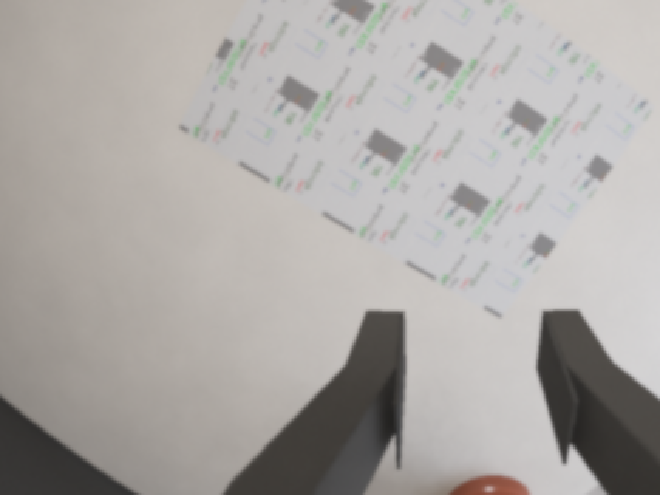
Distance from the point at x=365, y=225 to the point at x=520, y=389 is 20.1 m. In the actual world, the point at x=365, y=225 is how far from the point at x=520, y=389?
20.1 m can't be right. It looks like about 20.1 centimetres.
